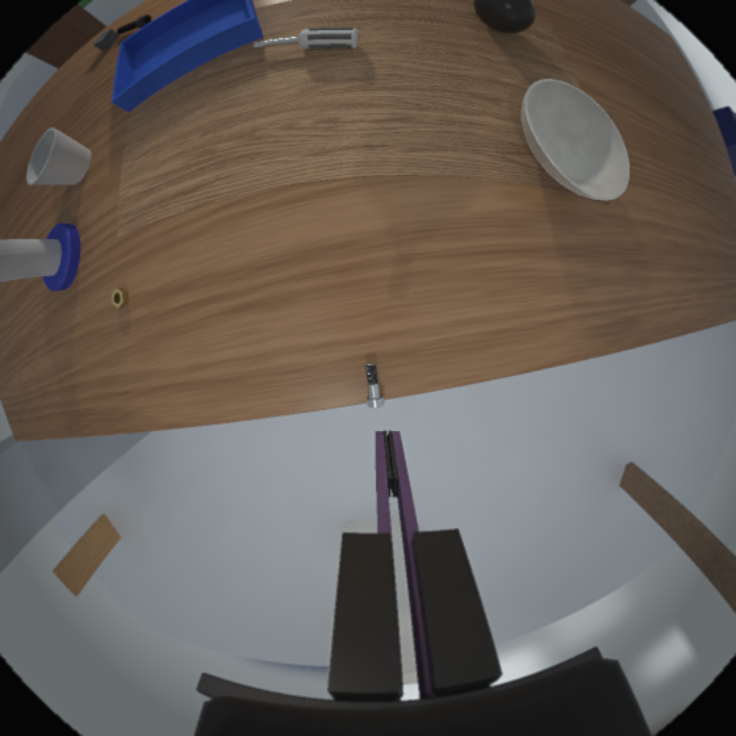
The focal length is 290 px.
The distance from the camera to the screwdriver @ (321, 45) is 6 inches.
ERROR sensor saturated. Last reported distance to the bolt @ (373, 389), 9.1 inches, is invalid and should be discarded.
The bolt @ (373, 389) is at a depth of 9.7 inches.
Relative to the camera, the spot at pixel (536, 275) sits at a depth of 9.1 inches.
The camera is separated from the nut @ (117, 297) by 8.9 inches.
